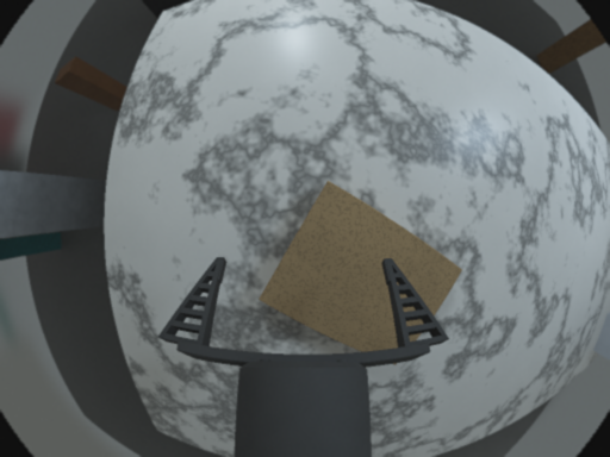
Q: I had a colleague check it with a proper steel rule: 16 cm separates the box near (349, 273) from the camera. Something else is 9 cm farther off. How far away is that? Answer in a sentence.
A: Going by the figure you gave, it's 25 cm.
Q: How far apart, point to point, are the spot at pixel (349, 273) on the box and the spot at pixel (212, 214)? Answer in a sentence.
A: Going straight from the spot at pixel (349, 273) on the box to the spot at pixel (212, 214) covers 13 cm.
